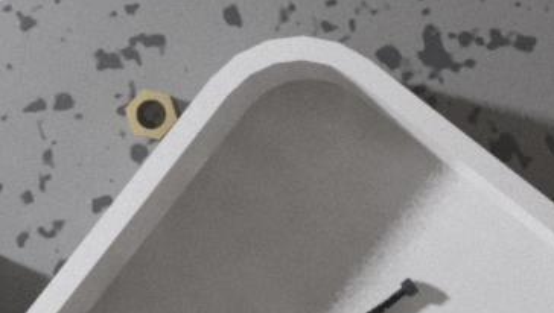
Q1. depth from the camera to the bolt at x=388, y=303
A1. The depth is 230 mm.

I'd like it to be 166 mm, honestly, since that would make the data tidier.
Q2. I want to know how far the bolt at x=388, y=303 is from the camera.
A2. Its depth is about 230 mm.

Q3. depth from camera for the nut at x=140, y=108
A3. It's about 247 mm away.

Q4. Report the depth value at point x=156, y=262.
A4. Approximately 246 mm.

